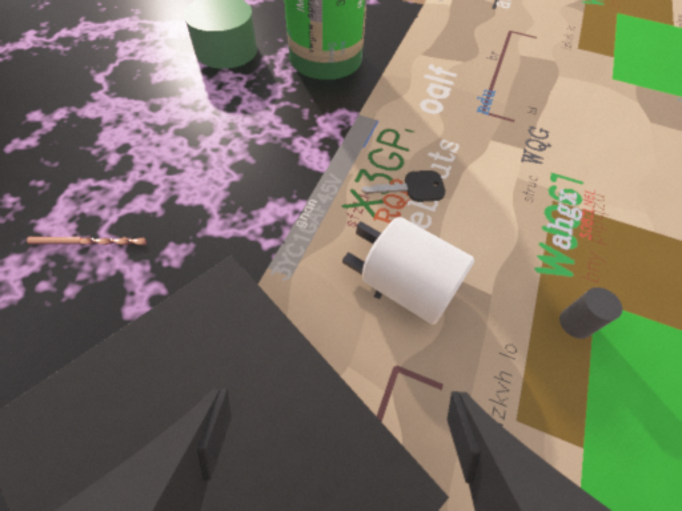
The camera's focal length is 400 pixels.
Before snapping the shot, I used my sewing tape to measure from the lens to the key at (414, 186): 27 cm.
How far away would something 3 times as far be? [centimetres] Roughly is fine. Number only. 81
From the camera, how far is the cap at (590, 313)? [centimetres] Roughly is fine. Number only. 20
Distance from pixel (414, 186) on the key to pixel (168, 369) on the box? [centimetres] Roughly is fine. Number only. 18
